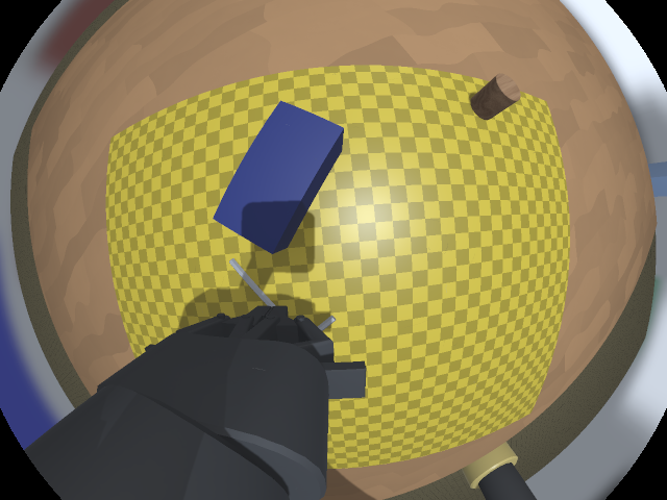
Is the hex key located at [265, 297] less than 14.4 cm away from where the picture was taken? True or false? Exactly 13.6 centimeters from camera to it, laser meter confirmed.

True

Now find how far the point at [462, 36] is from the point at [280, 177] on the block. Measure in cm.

21.4

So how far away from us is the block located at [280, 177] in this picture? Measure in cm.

9.9

